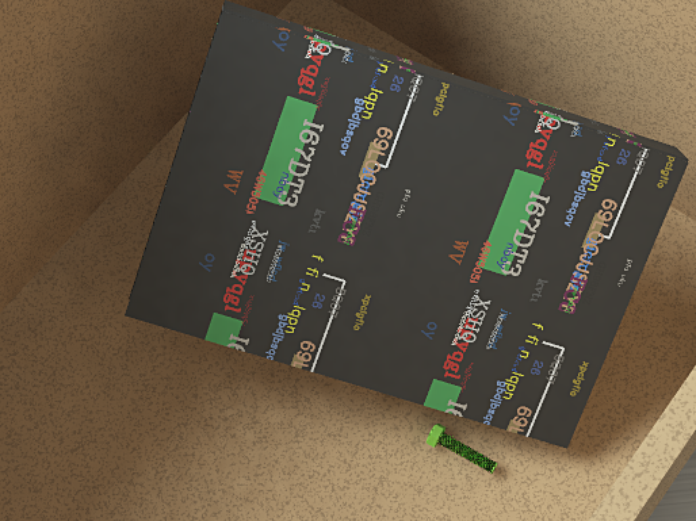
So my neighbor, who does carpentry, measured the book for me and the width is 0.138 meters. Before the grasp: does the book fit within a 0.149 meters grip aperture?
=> yes
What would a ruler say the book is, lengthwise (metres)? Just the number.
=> 0.198
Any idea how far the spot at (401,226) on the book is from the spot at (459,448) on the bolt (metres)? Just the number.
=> 0.109
